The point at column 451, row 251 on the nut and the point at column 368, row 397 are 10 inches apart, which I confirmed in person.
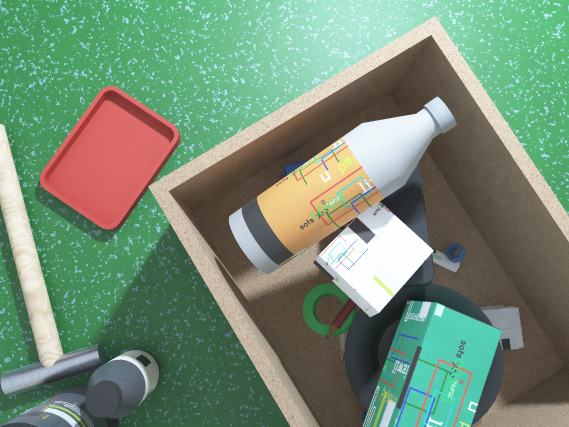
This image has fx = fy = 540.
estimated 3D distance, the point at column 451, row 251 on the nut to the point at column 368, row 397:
10 inches
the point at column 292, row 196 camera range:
25 inches
